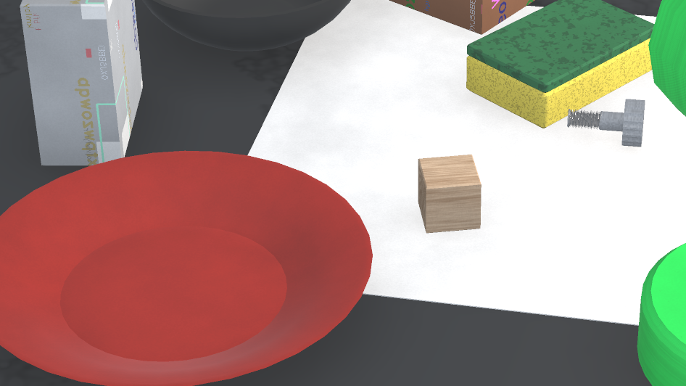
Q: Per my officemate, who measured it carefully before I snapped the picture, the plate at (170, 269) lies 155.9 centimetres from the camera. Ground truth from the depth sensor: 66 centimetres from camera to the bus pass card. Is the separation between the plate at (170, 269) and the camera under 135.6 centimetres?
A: no
